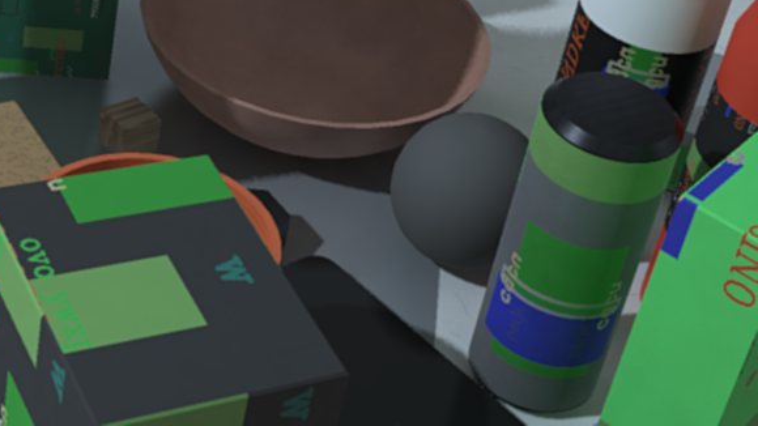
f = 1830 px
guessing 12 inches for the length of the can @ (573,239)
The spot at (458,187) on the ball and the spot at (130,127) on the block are 5.9 inches apart.
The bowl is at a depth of 35.4 inches.
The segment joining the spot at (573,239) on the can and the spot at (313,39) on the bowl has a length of 10.4 inches.
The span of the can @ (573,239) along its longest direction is 5.5 inches.
